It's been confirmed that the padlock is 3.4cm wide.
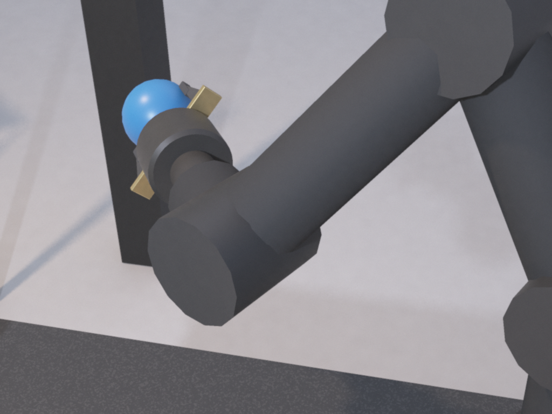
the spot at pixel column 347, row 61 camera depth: 347.2cm
